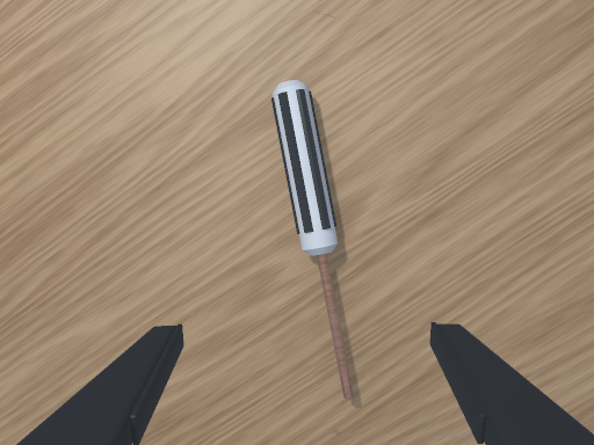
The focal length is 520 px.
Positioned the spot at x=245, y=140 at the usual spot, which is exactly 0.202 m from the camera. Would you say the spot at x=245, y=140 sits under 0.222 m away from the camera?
Yep.

